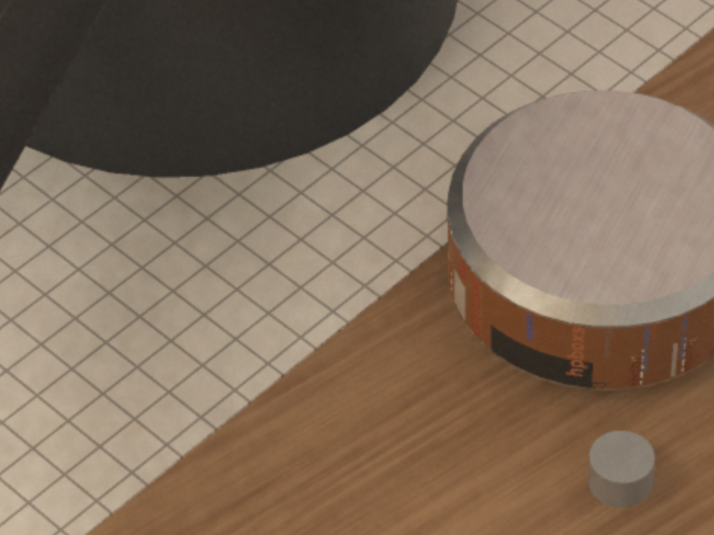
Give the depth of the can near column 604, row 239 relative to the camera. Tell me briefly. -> Estimated at 76.7 cm.
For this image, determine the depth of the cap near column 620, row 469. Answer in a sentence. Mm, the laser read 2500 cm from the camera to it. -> That 2500 cm doesn't fit this picture. I'd estimate 74.9 cm.
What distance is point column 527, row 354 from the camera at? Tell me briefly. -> Maybe 77.1 cm.
